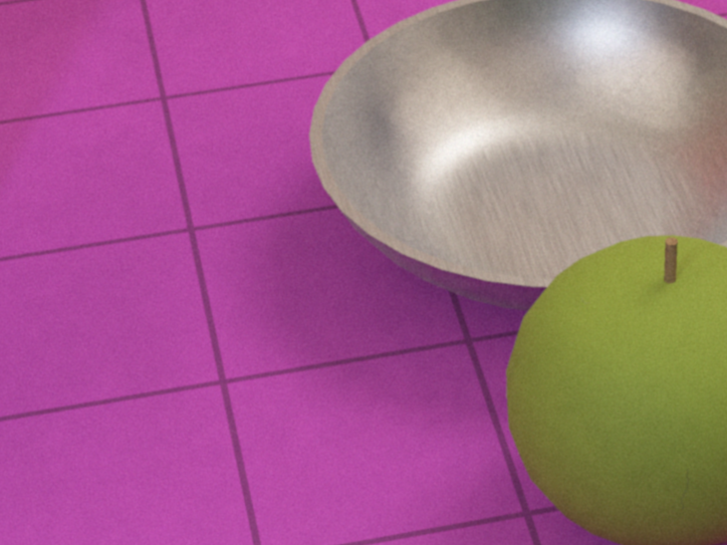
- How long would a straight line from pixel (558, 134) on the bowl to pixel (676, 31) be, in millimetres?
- The distance from pixel (558, 134) on the bowl to pixel (676, 31) is 41 mm.
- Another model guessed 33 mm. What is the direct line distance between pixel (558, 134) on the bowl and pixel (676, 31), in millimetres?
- The Euclidean distance from pixel (558, 134) on the bowl to pixel (676, 31) measures 41 mm.
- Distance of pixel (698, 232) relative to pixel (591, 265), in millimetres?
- The segment joining pixel (591, 265) and pixel (698, 232) has a length of 99 mm.
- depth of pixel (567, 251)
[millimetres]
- Relative to the camera, pixel (567, 251) sits at a depth of 573 mm.
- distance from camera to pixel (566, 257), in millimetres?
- The z-distance from the camera to pixel (566, 257) is 571 mm.
